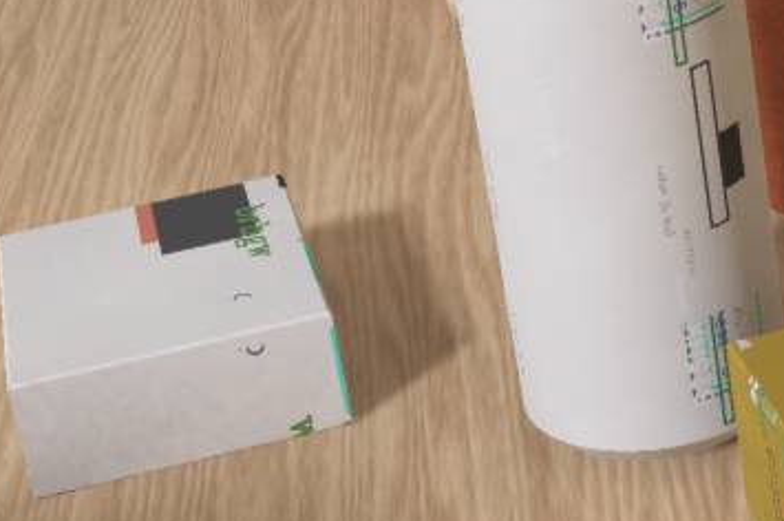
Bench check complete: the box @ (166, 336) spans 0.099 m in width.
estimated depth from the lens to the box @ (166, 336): 0.8 m.
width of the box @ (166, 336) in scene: 0.099 m.
